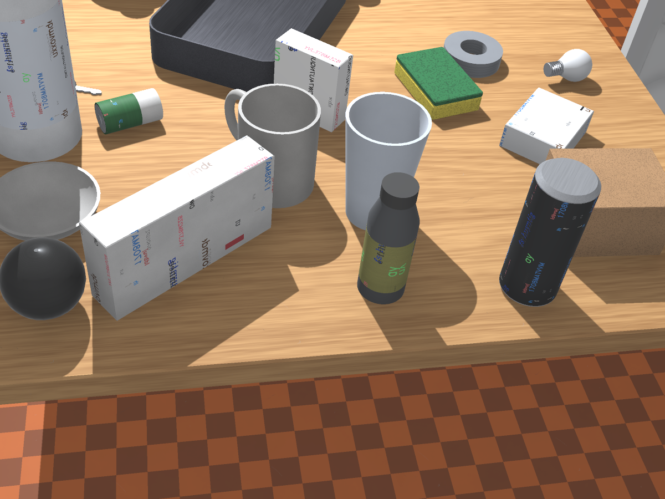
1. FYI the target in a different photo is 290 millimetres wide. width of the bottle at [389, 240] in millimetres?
41 millimetres
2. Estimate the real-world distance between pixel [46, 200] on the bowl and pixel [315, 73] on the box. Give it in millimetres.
291 millimetres
